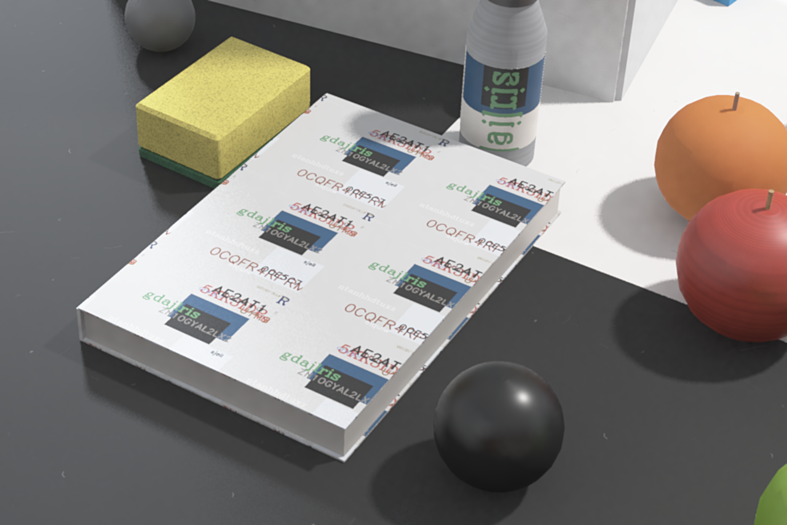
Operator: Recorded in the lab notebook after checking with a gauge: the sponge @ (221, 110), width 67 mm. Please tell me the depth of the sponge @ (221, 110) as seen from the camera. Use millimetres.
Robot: Around 983 mm.
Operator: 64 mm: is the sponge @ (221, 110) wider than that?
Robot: Yes.
